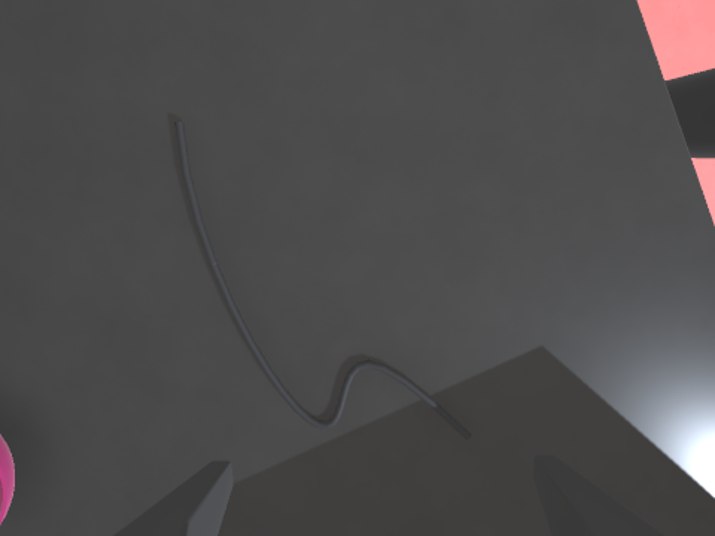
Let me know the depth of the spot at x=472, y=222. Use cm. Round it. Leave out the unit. 42
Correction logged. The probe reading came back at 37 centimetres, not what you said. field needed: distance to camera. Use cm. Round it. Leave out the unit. 37
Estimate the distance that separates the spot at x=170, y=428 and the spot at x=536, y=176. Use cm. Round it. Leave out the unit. 34
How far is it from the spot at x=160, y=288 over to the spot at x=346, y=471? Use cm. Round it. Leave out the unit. 20
